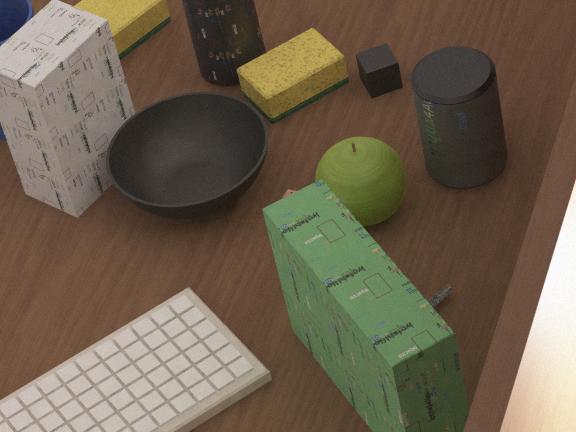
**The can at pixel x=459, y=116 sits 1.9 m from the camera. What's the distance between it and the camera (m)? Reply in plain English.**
1.9 m.

